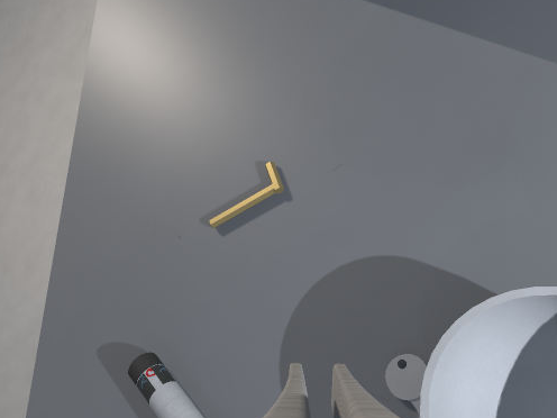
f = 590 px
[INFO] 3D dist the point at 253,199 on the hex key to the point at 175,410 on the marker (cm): 11
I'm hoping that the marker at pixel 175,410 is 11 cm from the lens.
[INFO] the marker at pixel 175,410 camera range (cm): 28
